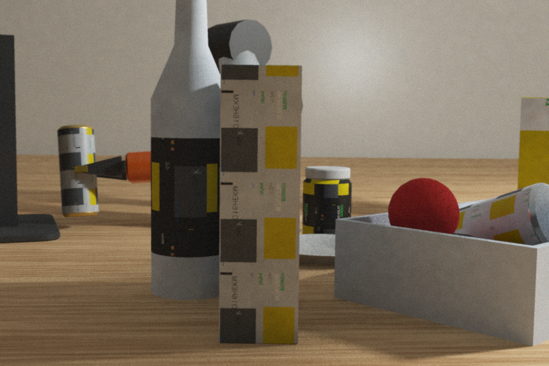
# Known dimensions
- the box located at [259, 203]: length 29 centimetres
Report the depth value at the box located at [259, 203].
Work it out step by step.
True span = 29.0 cm, as given
Endpoints: (258, 343), (261, 64)
Span in pixels = sqrt((261 - 258)**2 + (343 - 64)**2) = 279 px
Focal length ~ 730 px
Distance = focal length * true span / span in pixels = 730 * 29.0 / 279 = 75.9 cm
